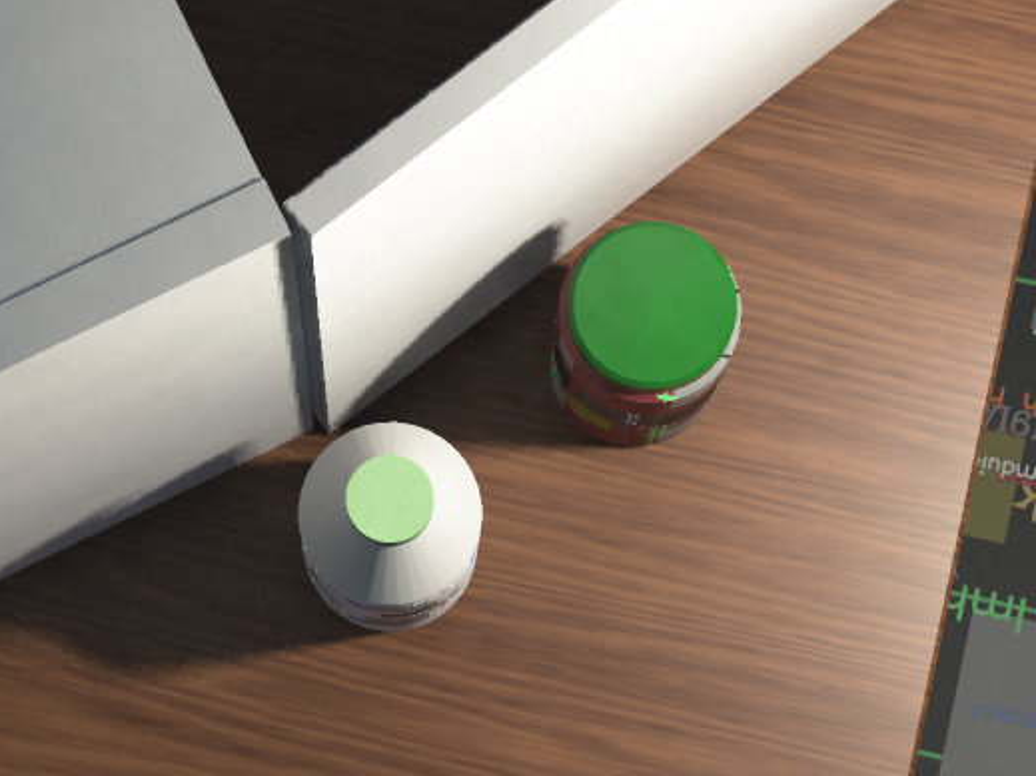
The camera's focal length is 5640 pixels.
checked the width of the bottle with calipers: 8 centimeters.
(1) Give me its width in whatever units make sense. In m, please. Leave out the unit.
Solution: 0.08
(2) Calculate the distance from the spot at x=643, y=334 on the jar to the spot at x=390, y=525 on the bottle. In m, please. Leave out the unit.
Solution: 0.14
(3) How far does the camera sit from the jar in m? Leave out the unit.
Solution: 2.47
